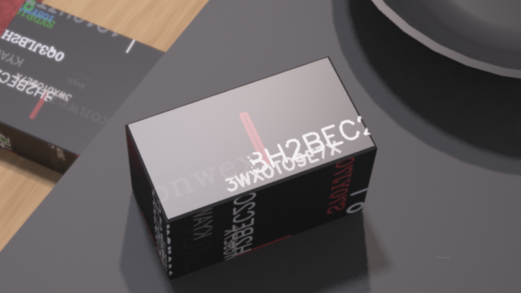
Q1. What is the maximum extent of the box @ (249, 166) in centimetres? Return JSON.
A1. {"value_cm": 7.6}

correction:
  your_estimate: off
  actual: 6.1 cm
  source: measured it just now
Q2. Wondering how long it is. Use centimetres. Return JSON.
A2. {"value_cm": 6.1}

